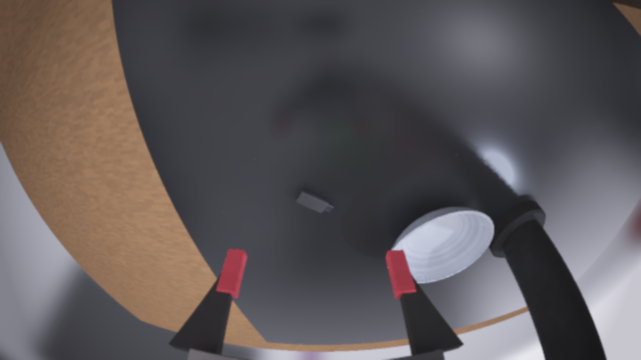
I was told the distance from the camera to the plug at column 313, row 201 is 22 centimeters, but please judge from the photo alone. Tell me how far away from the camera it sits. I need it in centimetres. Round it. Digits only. 20
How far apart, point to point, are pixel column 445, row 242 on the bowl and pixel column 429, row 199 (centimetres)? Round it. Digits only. 7
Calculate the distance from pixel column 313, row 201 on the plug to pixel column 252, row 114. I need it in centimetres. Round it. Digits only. 9
